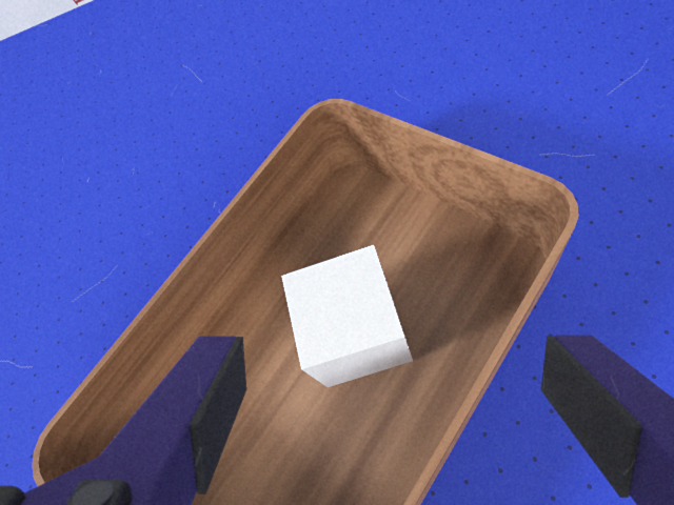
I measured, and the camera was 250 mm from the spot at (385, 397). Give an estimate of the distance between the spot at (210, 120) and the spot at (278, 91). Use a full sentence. The segment joining the spot at (210, 120) and the spot at (278, 91) has a length of 62 mm.
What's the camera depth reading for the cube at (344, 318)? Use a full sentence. Along the camera's viewing axis, the cube at (344, 318) is 221 mm out.
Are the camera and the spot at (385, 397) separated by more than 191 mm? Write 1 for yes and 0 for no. 1
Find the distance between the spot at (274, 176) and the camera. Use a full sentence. In camera coordinates, the spot at (274, 176) has a depth of 271 mm.
